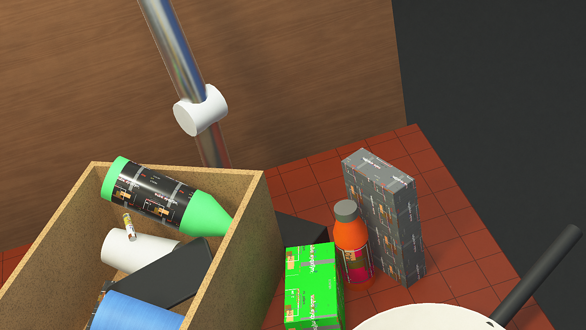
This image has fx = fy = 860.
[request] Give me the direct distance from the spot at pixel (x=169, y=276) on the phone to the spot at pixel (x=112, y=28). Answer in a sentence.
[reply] From the spot at pixel (x=169, y=276) on the phone to the spot at pixel (x=112, y=28) it is 16.1 inches.
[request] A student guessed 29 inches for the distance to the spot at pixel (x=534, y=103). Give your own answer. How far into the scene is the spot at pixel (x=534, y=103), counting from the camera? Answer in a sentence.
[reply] The spot at pixel (x=534, y=103) has a depth from the camera of 107.5 inches.
